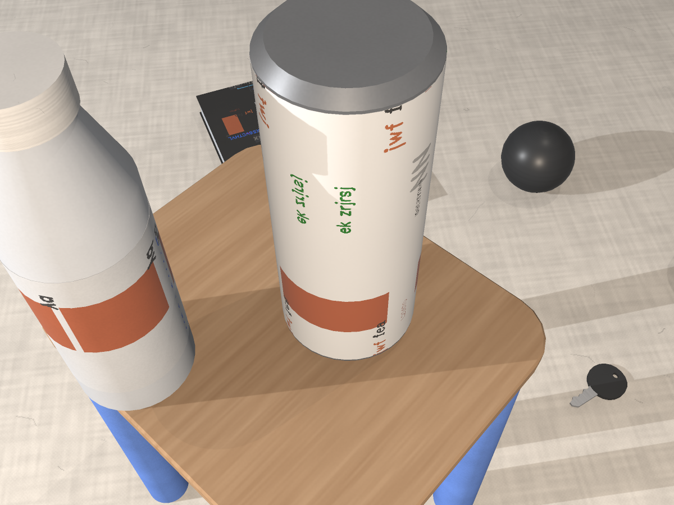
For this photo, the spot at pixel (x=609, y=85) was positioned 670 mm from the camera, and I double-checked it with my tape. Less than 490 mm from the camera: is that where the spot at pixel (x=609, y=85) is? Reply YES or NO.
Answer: NO.
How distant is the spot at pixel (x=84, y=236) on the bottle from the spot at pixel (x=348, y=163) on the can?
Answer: The distance from the spot at pixel (x=348, y=163) on the can to the spot at pixel (x=84, y=236) on the bottle is 72 mm.
